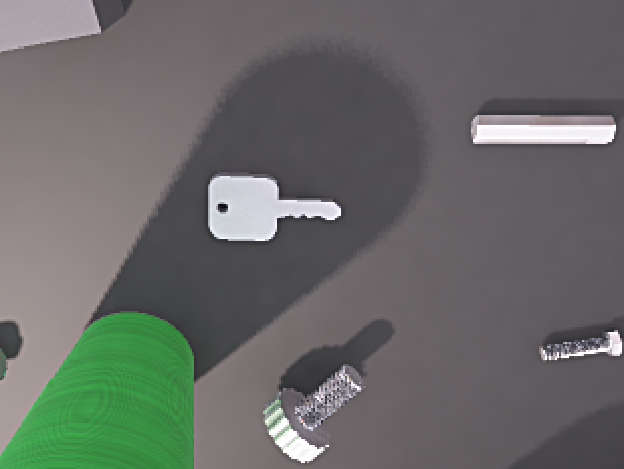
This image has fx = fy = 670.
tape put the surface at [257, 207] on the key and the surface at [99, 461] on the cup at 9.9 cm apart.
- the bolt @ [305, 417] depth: 25.6 cm.
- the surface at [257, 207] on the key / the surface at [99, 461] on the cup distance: 9.9 cm.
